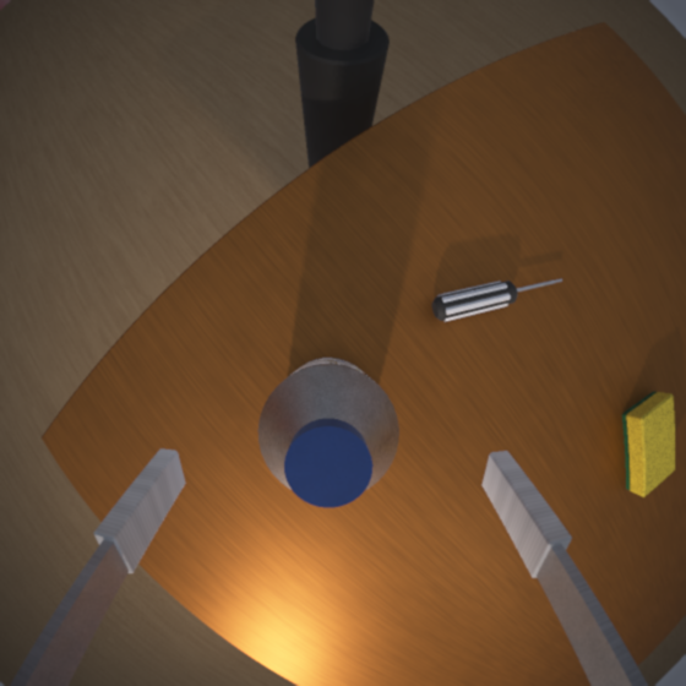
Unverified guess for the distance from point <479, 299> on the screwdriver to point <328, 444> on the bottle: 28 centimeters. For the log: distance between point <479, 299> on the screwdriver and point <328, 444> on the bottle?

They're about 18 centimeters apart.

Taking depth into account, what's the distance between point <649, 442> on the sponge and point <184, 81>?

Around 156 centimeters.

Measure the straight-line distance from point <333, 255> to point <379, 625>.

About 34 centimeters, straight-line.

